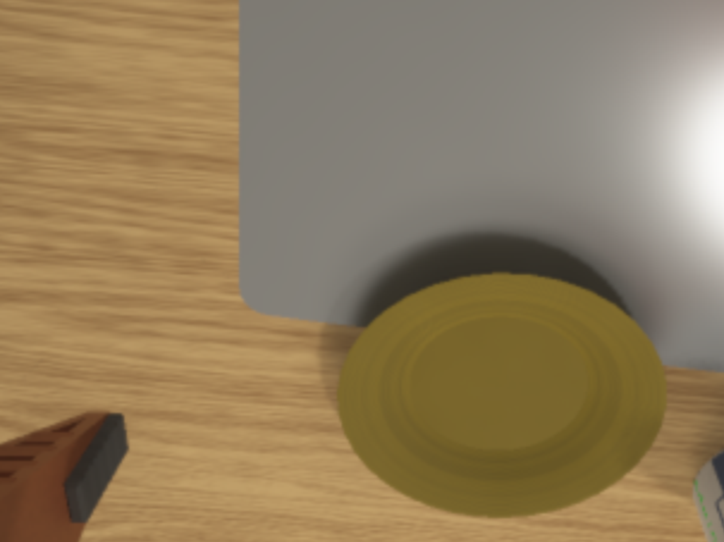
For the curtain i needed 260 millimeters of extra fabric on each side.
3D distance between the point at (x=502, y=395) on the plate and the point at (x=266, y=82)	189 millimeters.
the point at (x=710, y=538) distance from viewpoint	369 millimeters.
